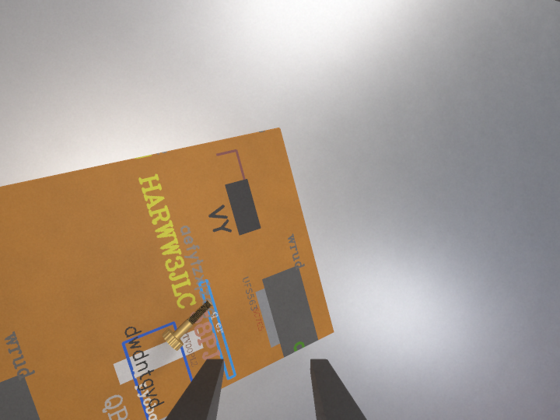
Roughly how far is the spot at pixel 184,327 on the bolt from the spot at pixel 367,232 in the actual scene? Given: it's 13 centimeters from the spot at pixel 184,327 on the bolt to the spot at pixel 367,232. 13 centimeters
